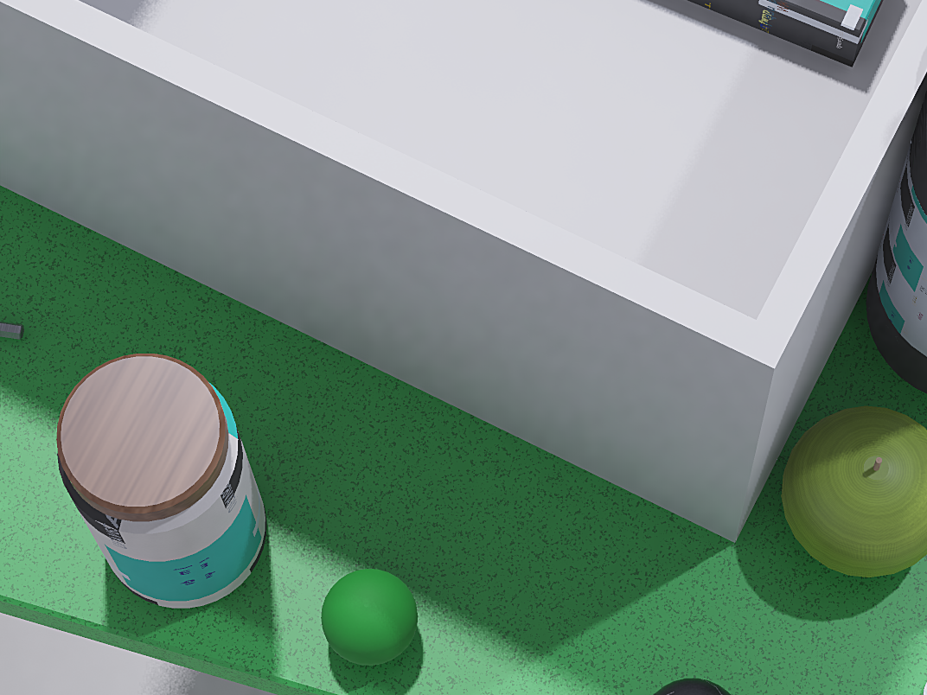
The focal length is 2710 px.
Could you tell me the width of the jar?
0.066 meters
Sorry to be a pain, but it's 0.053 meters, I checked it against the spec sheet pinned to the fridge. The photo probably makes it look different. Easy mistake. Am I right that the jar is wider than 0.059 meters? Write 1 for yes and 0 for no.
0
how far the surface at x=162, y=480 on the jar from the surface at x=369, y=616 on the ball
0.1 meters
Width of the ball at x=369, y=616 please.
0.031 meters
